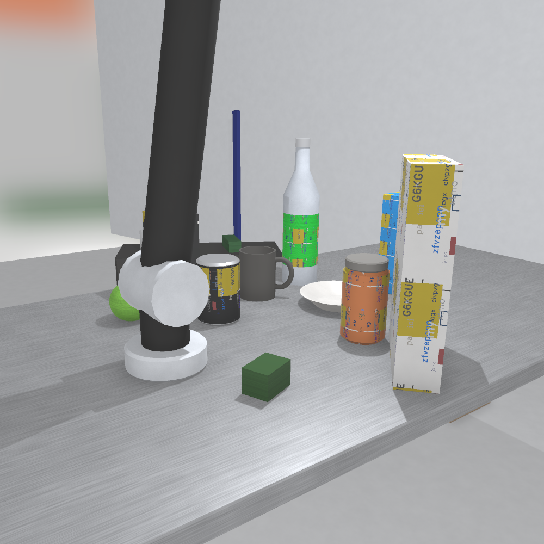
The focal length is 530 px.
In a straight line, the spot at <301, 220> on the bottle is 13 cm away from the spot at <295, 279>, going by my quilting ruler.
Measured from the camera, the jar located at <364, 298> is 80.7 cm away.
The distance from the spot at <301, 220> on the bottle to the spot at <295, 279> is 13 cm.
